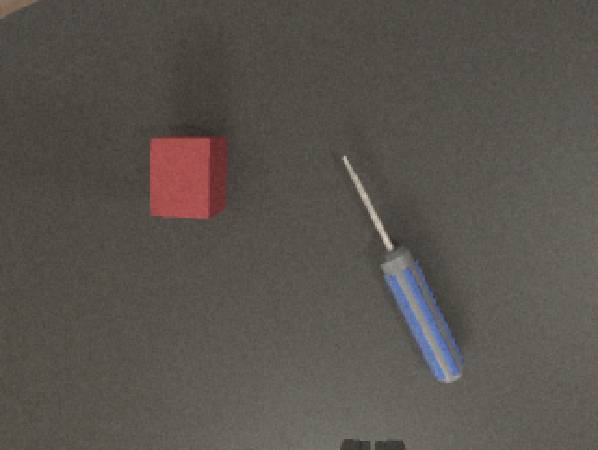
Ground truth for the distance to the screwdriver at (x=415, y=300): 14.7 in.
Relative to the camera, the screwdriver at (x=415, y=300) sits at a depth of 14.7 in.
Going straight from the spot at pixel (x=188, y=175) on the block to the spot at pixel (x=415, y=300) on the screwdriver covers 7 in.
